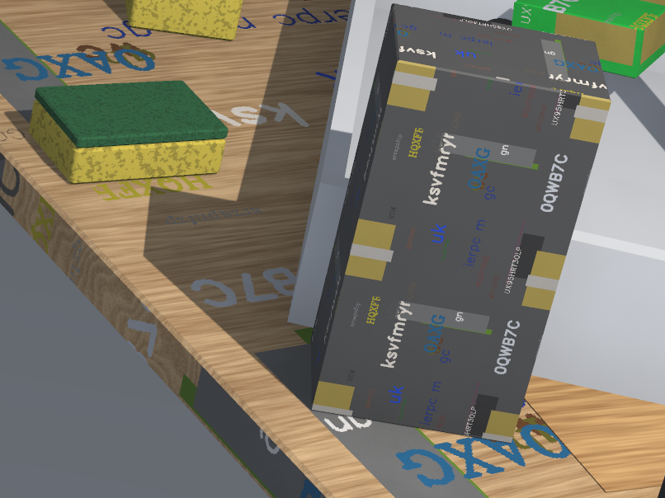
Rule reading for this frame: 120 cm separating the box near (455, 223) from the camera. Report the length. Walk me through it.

Distance from the camera ≈ 120.0 cm (your figure)
Edge pixels: (410, 427), (508, 25)
Size in pixels = √((508 - 410)² + (427 - 25)²) = 414 px
Focal length ≈ 2420 px
True size = distance from the camera × size in pixels / focal length = 120.0 × 414 / 2420 = 20.5 cm
